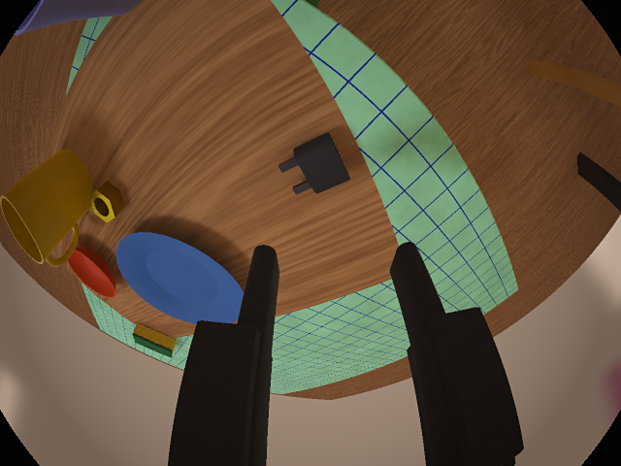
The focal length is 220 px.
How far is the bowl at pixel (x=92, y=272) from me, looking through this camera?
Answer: Roughly 26.1cm.
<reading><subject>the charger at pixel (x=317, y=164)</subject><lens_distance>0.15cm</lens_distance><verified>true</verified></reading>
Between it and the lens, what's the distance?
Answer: I think there's been a mix-up: it looks like 15.1cm, not 0.15cm.
